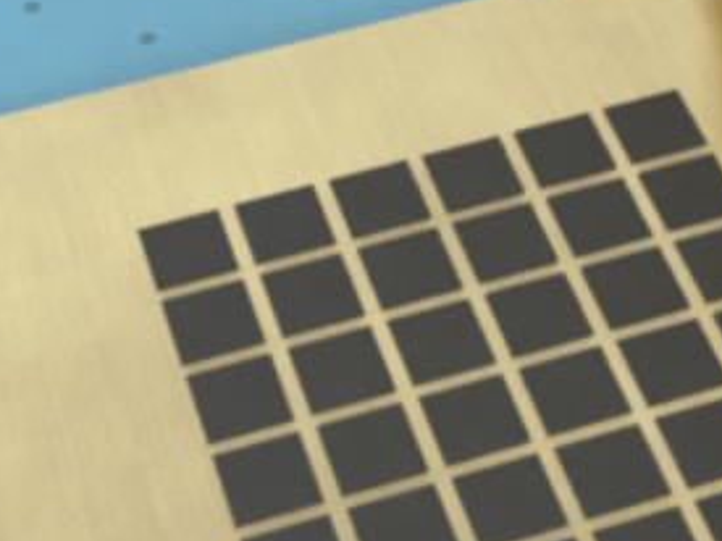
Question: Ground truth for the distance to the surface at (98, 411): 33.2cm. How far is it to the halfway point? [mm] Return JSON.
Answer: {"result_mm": 166}

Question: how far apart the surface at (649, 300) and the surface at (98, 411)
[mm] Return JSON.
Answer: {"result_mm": 75}

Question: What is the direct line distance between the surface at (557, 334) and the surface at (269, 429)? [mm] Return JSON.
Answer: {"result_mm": 41}

